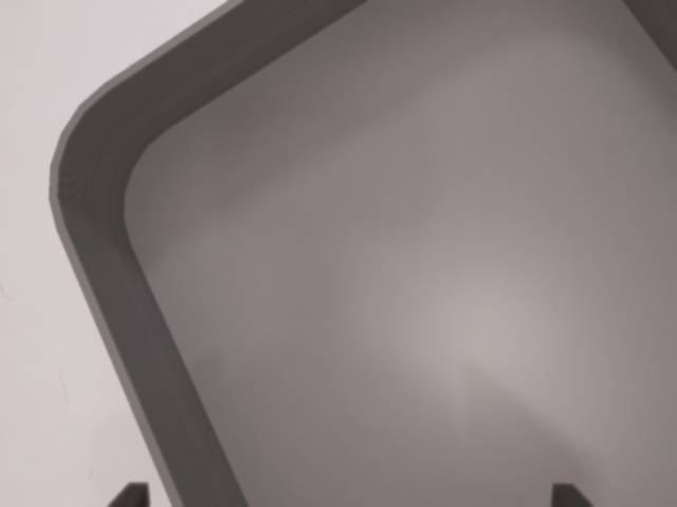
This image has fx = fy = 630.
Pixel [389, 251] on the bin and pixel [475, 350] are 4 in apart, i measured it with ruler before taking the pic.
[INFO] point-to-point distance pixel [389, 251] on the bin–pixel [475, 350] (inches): 4
